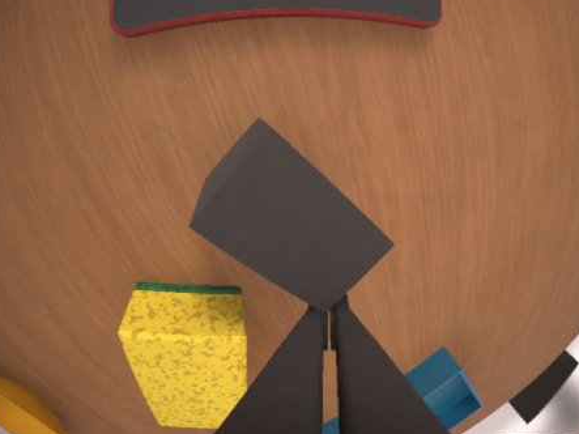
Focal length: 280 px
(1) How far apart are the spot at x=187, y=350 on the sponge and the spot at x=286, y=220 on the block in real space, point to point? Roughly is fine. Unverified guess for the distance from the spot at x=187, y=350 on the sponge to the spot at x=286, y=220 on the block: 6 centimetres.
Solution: approx 7 centimetres
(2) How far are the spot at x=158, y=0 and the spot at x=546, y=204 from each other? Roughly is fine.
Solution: Looks like 29 centimetres.
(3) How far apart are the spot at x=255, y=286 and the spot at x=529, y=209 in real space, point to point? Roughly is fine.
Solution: It comes to 21 centimetres.
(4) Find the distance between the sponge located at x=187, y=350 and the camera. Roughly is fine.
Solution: 10 centimetres from the camera.
